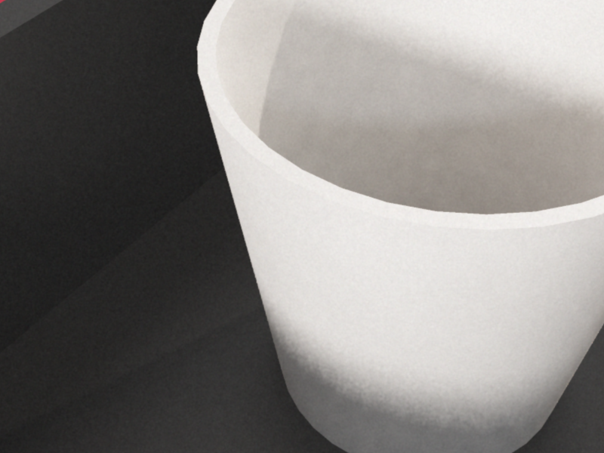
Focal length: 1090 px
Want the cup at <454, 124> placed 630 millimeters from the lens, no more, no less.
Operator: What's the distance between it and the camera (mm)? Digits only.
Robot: 233
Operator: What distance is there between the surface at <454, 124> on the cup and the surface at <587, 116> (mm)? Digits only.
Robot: 31
